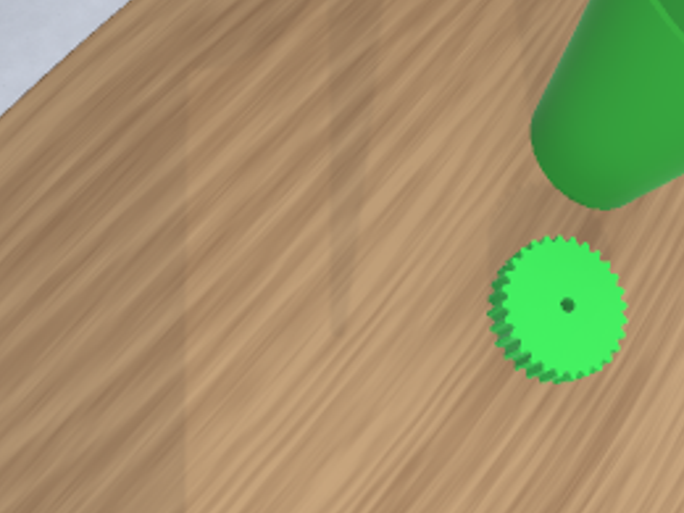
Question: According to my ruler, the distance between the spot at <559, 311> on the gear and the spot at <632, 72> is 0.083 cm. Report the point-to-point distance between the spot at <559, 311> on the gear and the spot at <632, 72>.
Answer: About 0.083m, going by the photo. Is 0.083 cm a typo?

